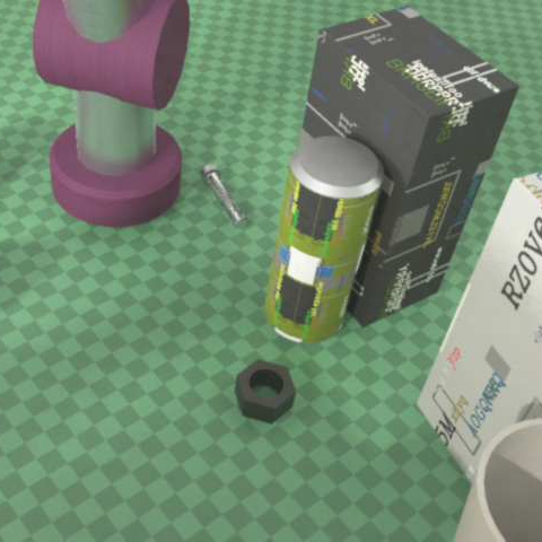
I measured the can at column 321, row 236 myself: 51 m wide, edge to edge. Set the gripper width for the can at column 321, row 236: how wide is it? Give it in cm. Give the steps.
51 m can't be right, so I'll go by the picture.
Depth ≈ 48.9 cm
Endpoints: (278, 228), (361, 251)
Apparent span = √((361 - 278)² + (251 - 228)²) = 86 px
Focal length ≈ 830 px
Physical span = depth · apparent span / focal length = 48.9 · 86 / 830 = 5.1 cm
